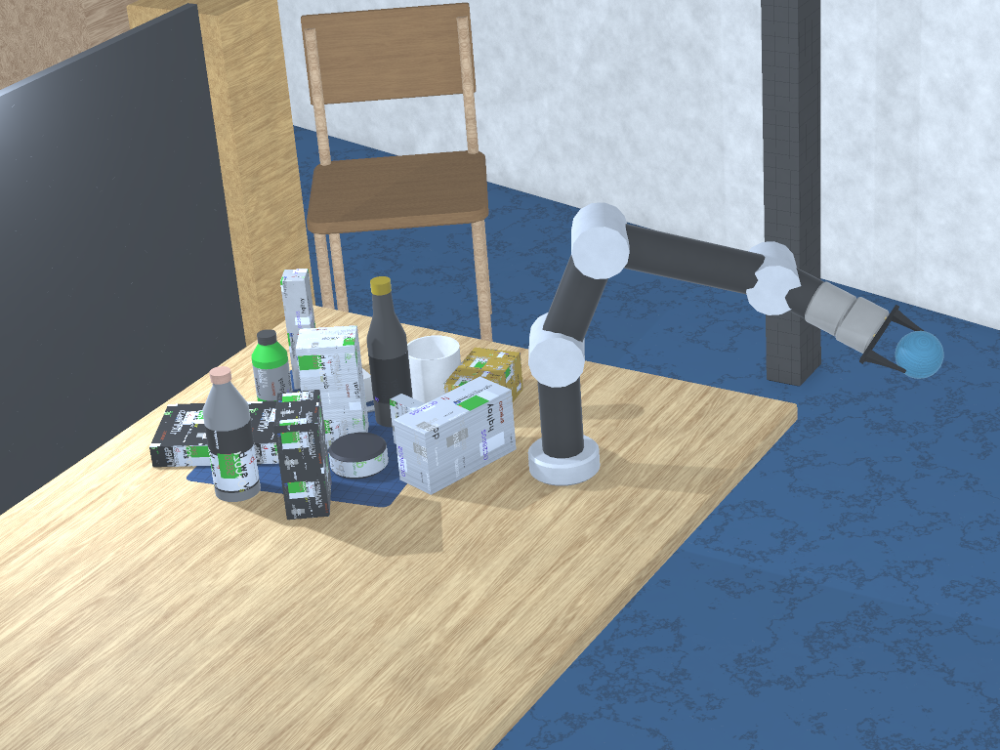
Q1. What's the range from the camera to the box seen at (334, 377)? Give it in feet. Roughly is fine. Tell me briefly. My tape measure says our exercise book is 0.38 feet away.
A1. 10 feet or so.

